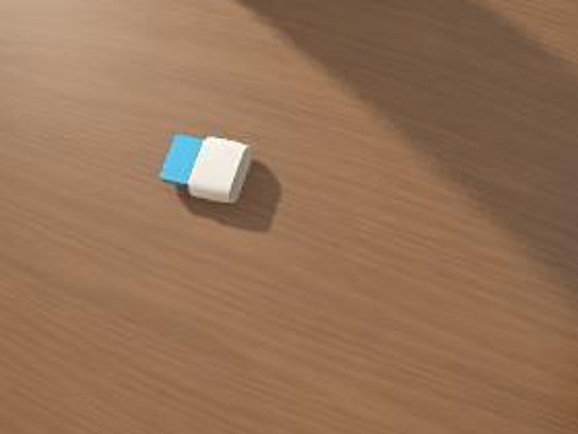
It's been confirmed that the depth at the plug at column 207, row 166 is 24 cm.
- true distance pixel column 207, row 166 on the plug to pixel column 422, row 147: 8.1 cm.
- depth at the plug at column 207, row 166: 24 cm.
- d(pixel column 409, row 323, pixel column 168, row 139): 12.4 cm.
